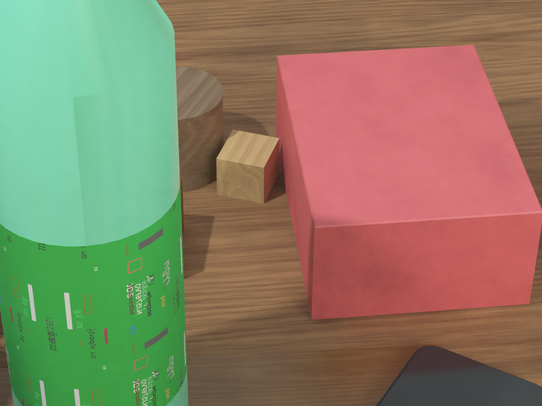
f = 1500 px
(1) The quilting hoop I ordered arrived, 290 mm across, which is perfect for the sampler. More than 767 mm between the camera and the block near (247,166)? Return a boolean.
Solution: true
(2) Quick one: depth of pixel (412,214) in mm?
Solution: 806 mm
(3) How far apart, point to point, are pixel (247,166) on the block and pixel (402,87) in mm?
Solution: 105 mm
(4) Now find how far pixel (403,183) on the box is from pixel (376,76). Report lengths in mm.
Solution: 108 mm
